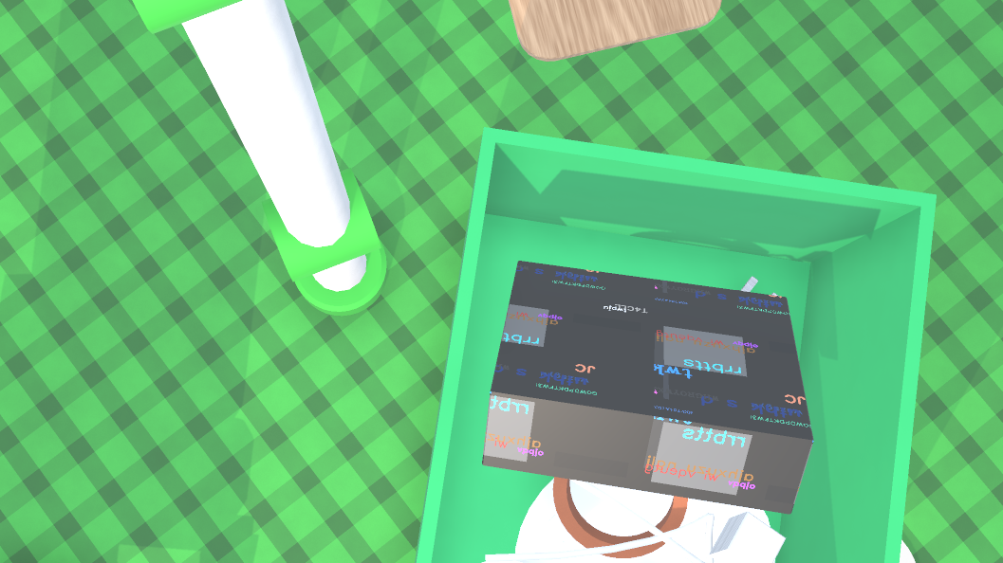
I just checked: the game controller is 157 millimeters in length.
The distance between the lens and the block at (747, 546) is 765 millimeters.
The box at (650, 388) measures 192 millimeters across.
